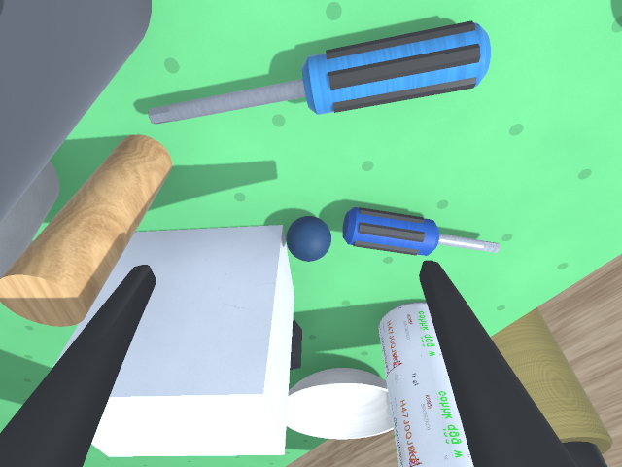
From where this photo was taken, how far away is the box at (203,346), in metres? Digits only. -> 0.149
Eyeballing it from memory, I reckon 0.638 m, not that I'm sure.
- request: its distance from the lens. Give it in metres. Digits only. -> 0.149
